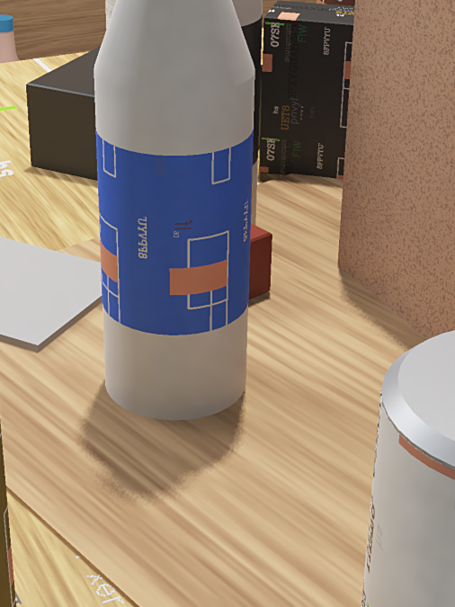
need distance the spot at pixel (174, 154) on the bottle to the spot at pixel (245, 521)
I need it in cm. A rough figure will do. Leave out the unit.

13

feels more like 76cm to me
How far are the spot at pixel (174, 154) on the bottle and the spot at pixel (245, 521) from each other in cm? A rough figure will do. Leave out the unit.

13

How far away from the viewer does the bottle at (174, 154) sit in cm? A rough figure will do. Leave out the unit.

45

